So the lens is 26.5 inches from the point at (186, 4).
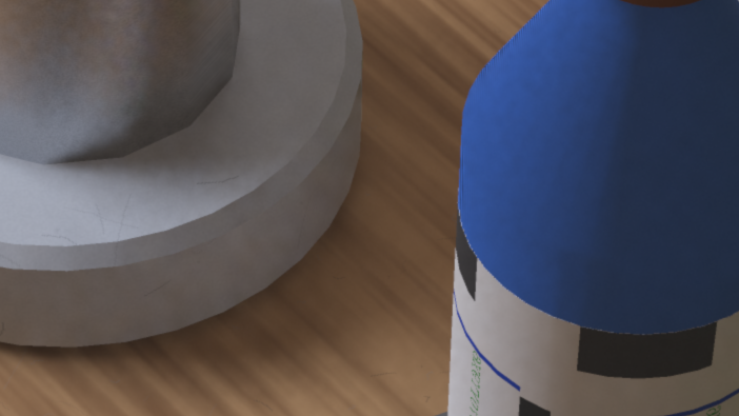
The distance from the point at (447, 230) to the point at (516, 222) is 6 inches.
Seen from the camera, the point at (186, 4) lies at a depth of 26.5 inches.
